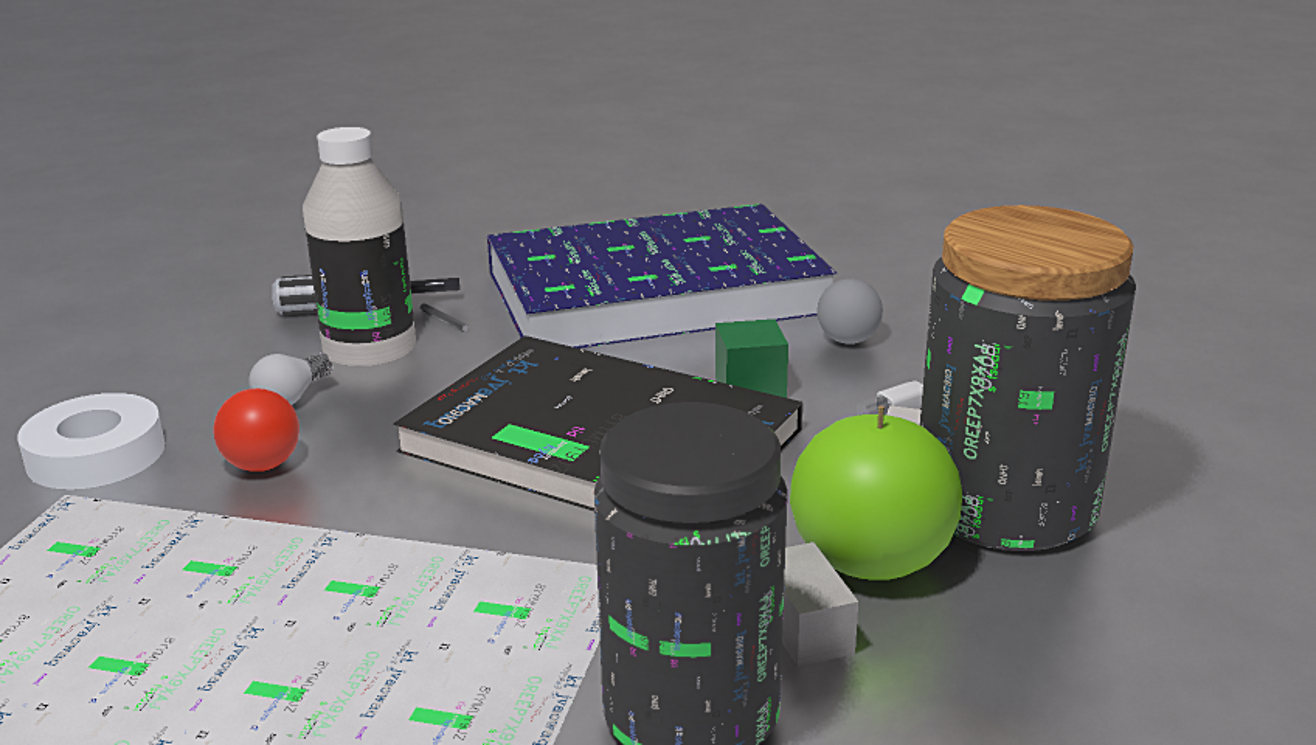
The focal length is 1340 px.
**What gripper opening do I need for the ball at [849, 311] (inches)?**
About 1.5 inches across.

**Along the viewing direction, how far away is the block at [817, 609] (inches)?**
It's 21.4 inches away.

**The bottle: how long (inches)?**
I make the bottle about 5.5 inches.

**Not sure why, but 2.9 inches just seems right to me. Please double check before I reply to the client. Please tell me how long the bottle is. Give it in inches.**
It's about 5.5 inches long.

